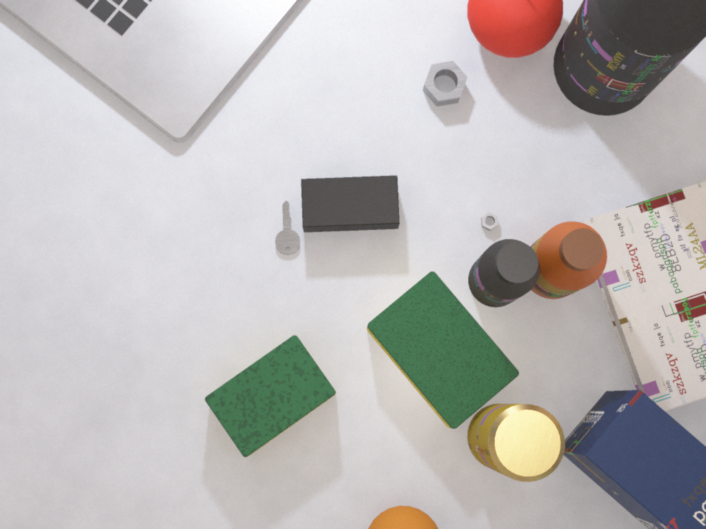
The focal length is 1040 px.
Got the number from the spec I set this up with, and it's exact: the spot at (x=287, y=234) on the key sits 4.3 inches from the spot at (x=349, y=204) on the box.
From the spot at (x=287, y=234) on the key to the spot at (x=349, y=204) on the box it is 4.3 inches.
